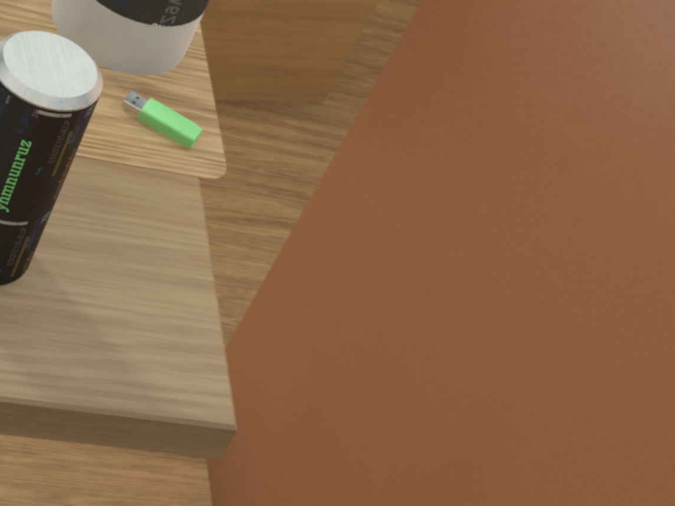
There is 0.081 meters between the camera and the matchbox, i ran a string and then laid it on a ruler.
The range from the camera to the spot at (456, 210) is 1.384 meters.
